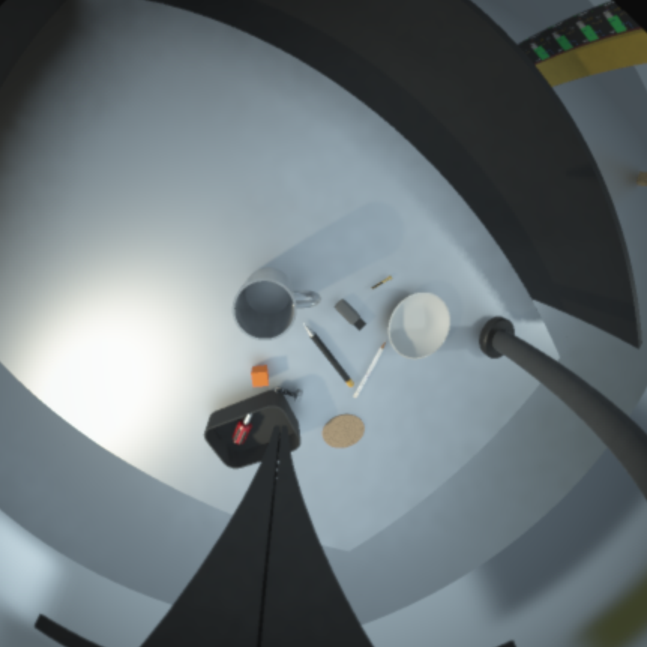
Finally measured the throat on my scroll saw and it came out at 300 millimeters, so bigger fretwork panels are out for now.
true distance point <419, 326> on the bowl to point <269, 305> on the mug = 265 millimeters
